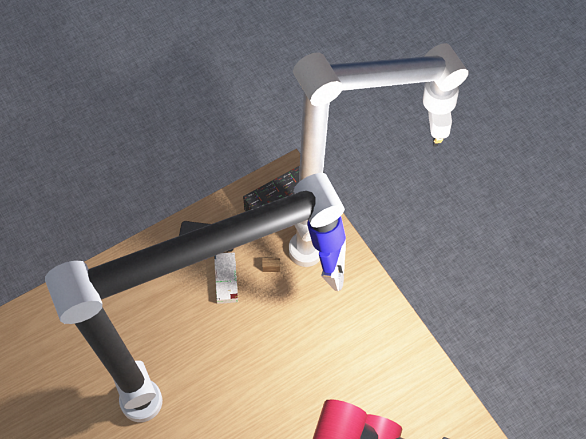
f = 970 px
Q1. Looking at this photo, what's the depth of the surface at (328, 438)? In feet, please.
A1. Approx. 6.3 ft

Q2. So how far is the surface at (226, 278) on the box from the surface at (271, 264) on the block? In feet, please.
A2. Approx. 0.4 ft

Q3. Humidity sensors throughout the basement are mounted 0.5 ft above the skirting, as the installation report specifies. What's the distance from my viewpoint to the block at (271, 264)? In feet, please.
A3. Approx. 7.8 ft

